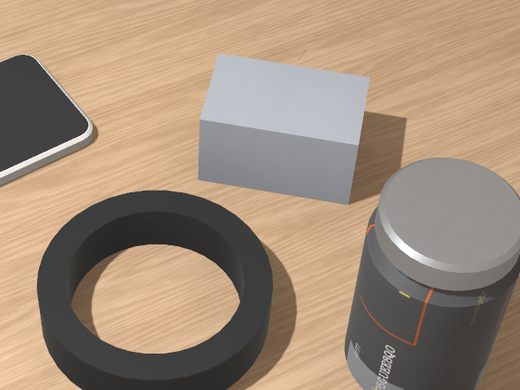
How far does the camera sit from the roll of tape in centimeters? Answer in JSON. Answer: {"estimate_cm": 49.8}
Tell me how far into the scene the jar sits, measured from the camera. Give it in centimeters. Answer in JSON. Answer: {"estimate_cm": 44.9}
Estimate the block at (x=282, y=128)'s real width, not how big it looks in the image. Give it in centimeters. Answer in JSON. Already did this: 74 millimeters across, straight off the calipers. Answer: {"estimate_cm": 7.4}
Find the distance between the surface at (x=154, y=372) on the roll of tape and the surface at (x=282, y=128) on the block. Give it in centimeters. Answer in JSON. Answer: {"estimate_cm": 13.4}
